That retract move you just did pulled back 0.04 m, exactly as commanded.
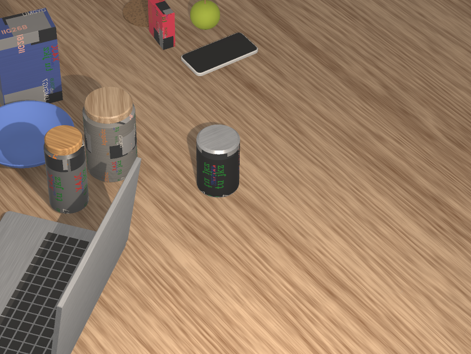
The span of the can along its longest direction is 0.13 m.
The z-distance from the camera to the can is 2.26 m.
